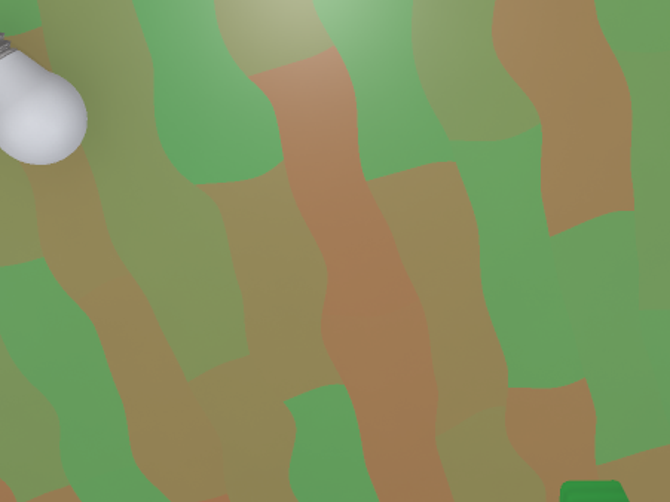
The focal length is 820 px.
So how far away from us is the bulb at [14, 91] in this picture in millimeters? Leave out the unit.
235
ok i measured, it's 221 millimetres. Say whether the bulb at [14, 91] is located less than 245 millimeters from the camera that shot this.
Yep
